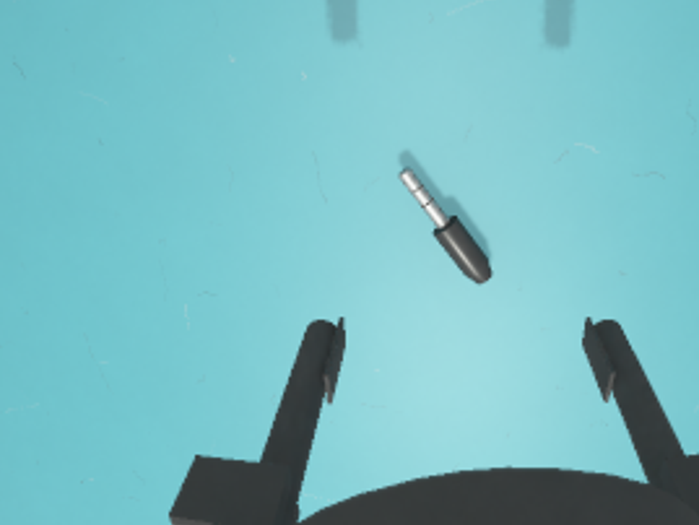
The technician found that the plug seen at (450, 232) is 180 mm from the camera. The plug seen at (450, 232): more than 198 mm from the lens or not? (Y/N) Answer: N
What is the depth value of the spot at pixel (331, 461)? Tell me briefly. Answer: 248 mm from the camera.
